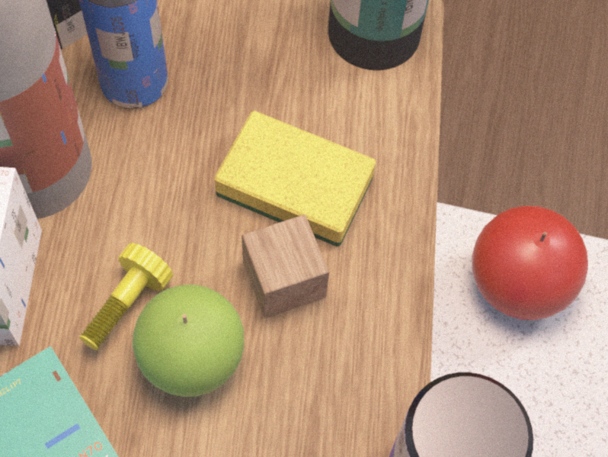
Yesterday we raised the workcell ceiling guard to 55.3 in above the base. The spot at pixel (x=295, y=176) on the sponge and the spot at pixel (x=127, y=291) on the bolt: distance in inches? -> 5.7 in
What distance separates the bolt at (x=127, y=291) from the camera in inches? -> 28.5 in
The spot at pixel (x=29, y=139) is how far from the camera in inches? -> 26.9 in
